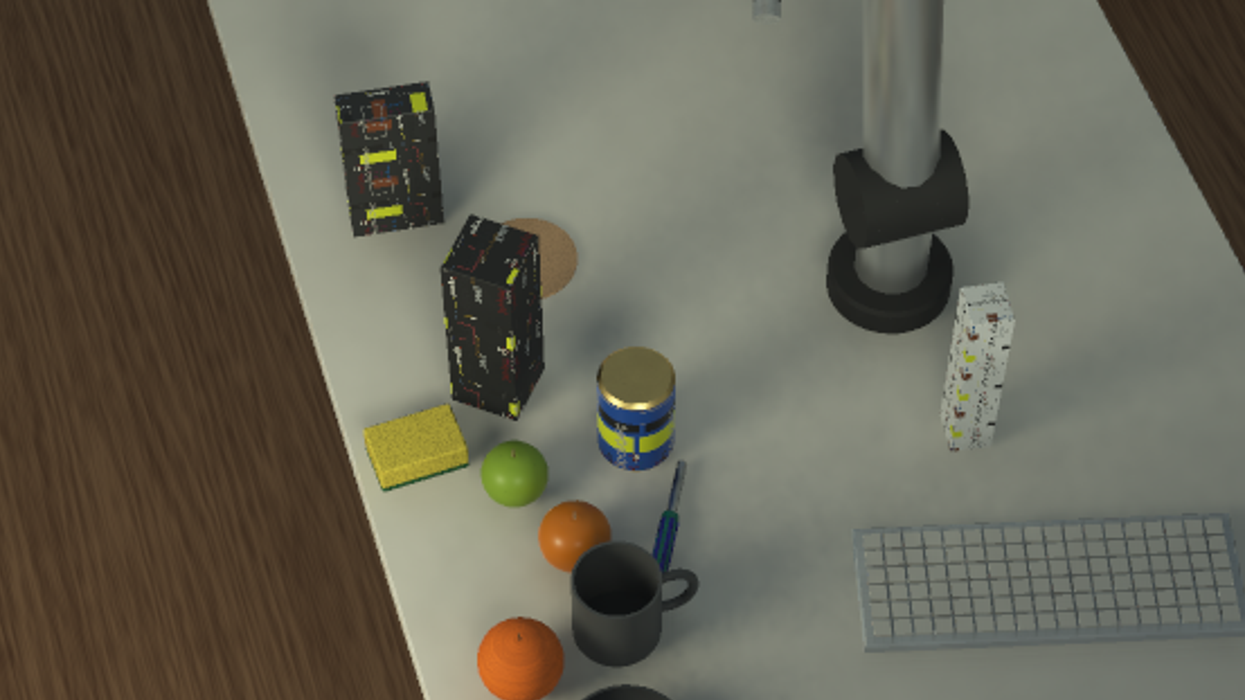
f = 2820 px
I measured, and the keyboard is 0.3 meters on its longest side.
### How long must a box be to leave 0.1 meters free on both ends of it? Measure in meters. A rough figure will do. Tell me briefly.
That would be 0.5 meters.

